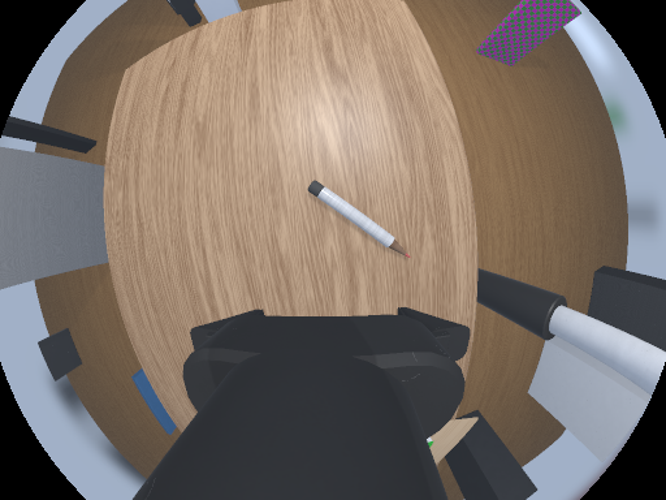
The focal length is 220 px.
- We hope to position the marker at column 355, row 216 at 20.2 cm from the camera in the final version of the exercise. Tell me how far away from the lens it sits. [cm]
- 21.8 cm
